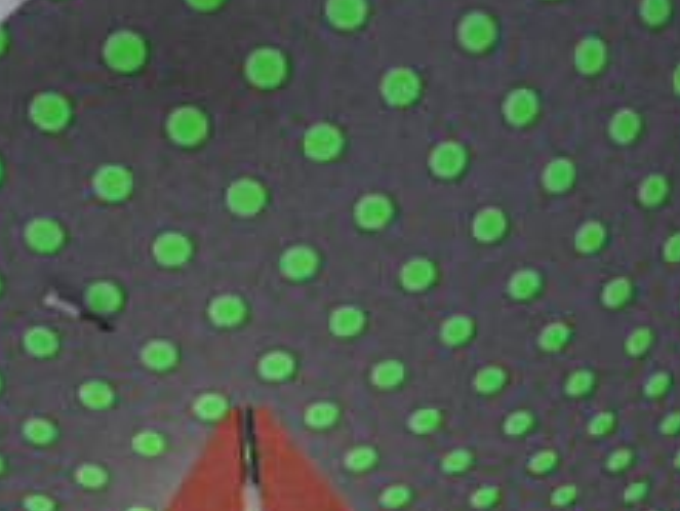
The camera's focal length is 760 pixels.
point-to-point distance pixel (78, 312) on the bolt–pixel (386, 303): 4.1 inches
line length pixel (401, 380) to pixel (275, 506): 5.8 inches
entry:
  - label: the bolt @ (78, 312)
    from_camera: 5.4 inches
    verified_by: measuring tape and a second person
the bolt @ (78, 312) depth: 5.4 inches
